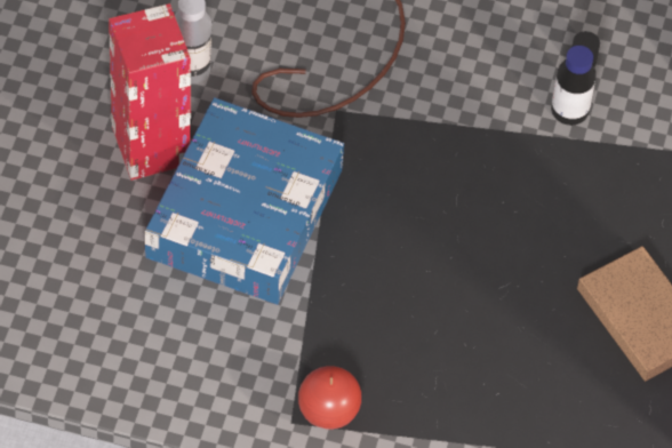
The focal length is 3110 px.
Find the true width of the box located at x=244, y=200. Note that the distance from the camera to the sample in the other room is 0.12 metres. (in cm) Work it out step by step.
Distance ≈ 342.8 cm
Endpoints: (177, 168), (311, 232)
Size in the image = √((311 - 177)² + (232 - 168)²) = 148 px
Actual size = distance · size in the image / focal length = 342.8 · 148 / 3110 = 16.3 cm
